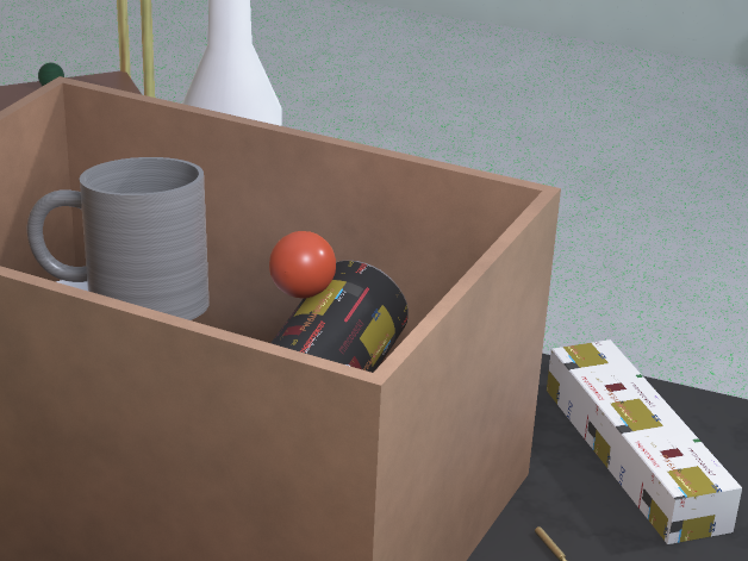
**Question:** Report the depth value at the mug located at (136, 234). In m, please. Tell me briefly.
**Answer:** The distance from the camera to the mug located at (136, 234) is 0.97 m.

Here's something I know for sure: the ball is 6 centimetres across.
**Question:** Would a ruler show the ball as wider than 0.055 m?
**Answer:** yes

